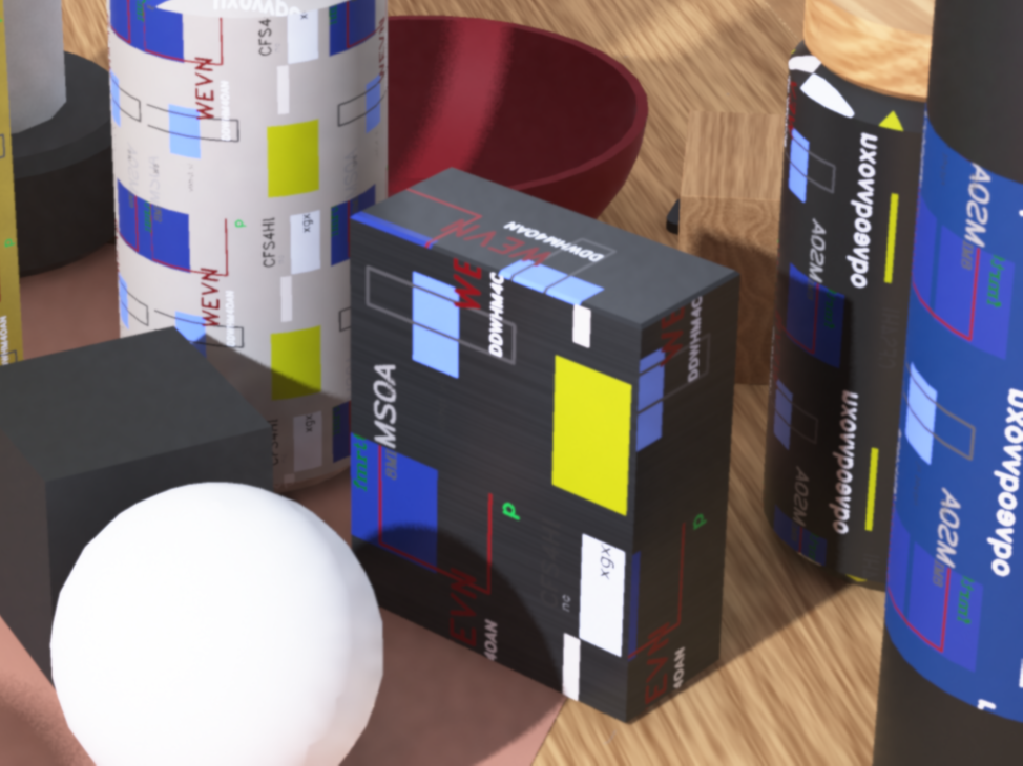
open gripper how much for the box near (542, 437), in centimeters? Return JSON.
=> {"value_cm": 8.5}
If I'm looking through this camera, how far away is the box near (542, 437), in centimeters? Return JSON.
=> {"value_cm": 69.9}
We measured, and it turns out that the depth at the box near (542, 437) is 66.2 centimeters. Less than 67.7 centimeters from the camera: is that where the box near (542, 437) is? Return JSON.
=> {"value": true}
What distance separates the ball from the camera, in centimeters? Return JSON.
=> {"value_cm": 61.3}
